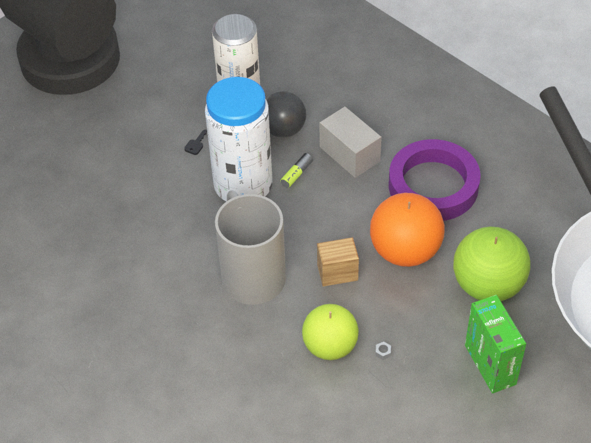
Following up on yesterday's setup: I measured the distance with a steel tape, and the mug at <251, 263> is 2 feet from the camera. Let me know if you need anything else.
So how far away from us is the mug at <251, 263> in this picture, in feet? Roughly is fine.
You said it's 2 feet.
